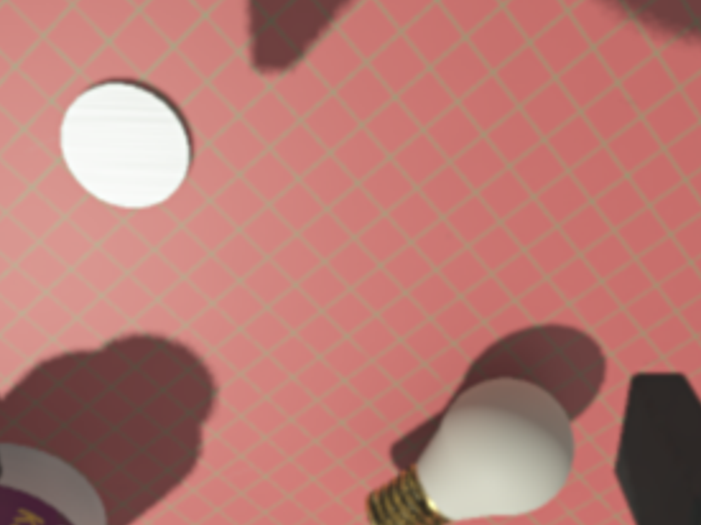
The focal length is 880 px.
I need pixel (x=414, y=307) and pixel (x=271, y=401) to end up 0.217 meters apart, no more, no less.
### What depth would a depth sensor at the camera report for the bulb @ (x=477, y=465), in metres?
0.184

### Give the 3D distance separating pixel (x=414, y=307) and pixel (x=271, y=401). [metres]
0.043

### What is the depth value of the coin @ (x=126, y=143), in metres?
0.183

